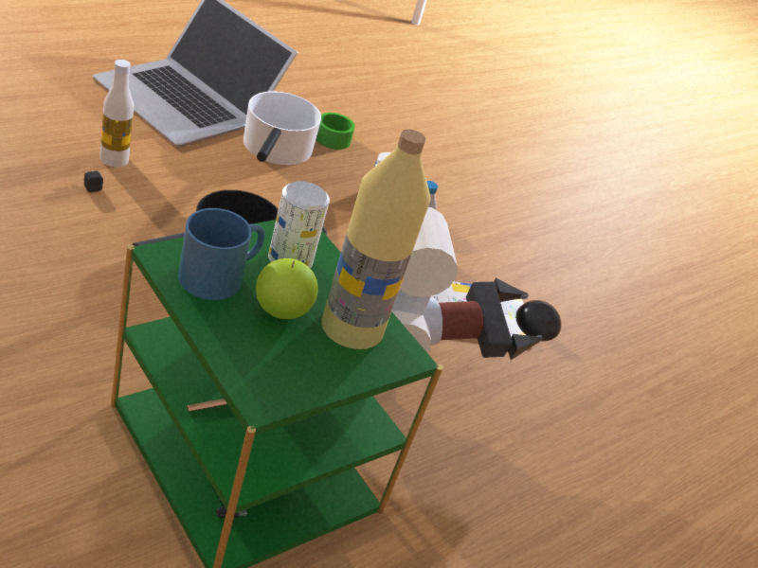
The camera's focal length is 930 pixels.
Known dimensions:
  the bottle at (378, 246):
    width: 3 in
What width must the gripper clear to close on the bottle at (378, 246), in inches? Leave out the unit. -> 3
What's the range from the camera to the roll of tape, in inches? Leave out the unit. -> 78.6
